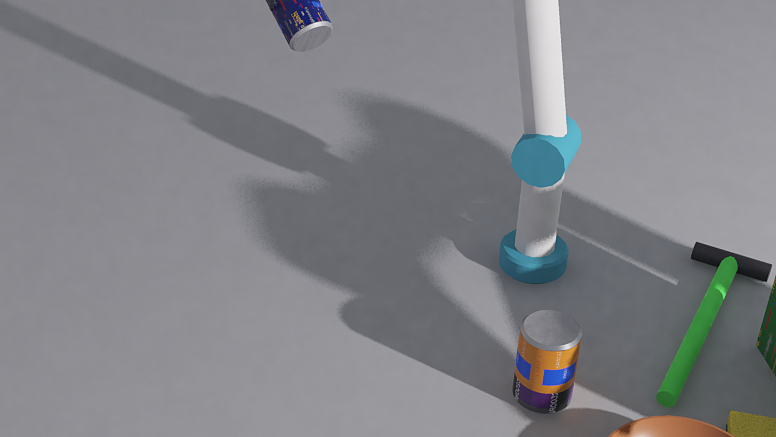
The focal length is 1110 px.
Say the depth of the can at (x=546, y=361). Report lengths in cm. 130cm
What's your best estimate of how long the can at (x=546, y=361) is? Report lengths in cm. 13cm
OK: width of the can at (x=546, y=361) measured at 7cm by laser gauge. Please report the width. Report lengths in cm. 7cm
